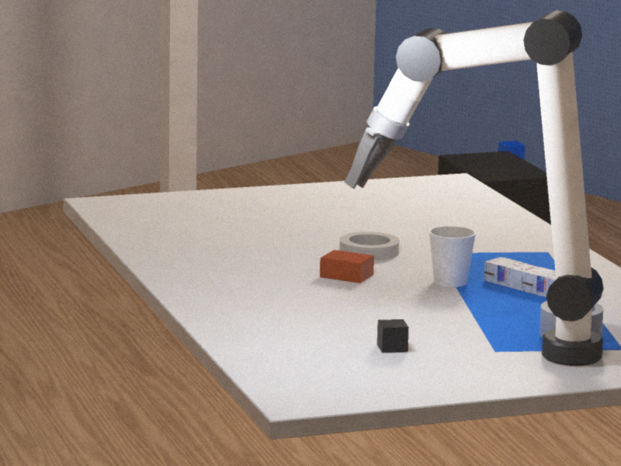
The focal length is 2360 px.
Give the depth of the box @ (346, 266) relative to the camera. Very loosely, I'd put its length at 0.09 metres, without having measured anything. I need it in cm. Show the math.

Actual size ≈ 9.7 cm
Edges: (320, 262), (374, 270)
Apparent size = √((374 - 320)² + (270 - 262)²) = 55 px
Depth = focal length · actual size / apparent size = 2360 · 9.7 / 55 = 416.2 cm
